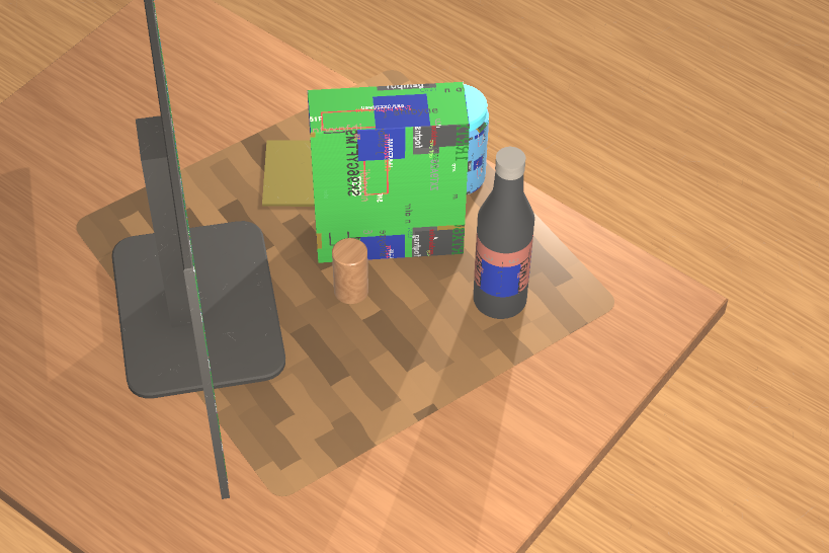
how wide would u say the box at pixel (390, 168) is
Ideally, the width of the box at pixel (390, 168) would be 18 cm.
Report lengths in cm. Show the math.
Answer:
Depth ≈ 181.0 cm
Edges: (313, 176), (467, 167)
Size in the image = √((467 − 313)² + (176 − 167)²) = 154 px
Focal length ≈ 1710 px
Physical size = depth × size in the image / focal length = 181.0 × 154 / 1710 = 16.3 cm
